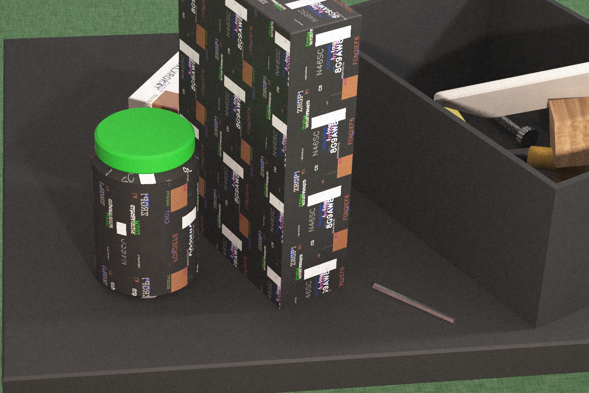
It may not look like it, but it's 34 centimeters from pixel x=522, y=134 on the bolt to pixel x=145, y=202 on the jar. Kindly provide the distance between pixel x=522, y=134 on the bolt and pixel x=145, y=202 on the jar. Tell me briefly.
It comes to 34 centimeters.
